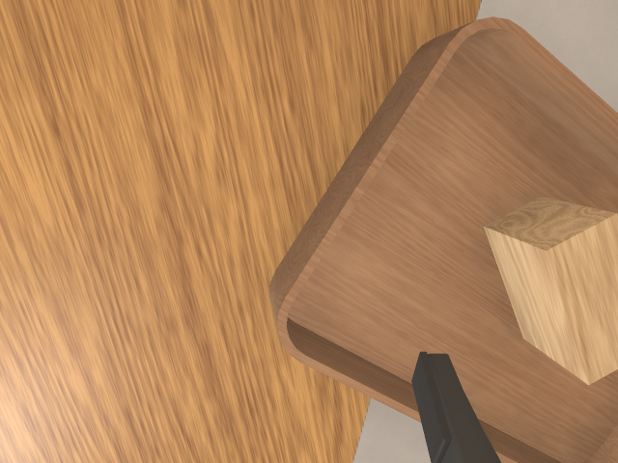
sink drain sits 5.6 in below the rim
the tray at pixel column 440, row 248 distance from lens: 9.4 in.
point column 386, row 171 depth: 8.8 in.
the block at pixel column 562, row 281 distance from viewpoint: 7.8 in.
